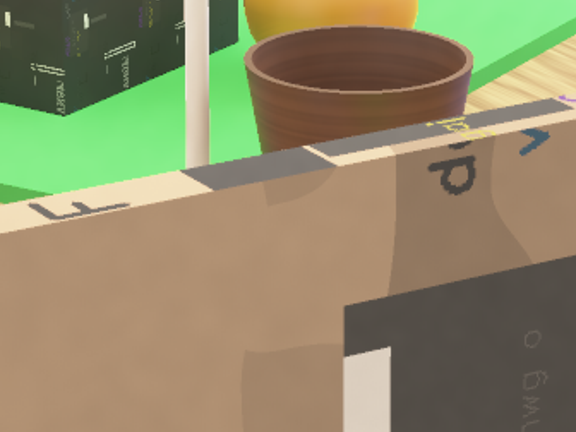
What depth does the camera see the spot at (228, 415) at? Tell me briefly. 103 cm, roughly.
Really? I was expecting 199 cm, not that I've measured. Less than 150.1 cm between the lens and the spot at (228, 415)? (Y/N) Y.
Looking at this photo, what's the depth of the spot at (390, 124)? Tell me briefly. Around 137.2 cm.
